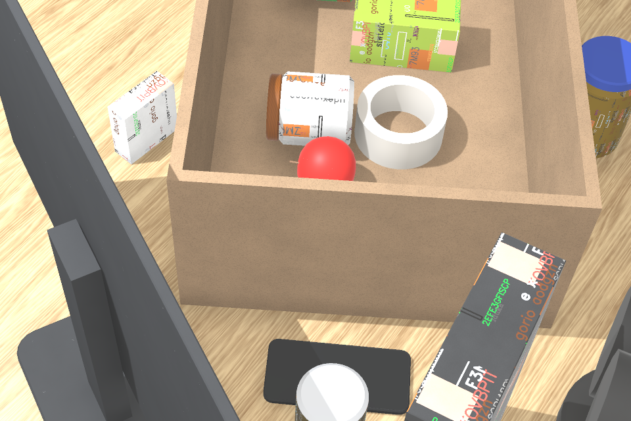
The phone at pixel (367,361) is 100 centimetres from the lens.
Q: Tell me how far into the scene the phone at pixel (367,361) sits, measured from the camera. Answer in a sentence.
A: The camera depth at the phone at pixel (367,361) is 100 centimetres.
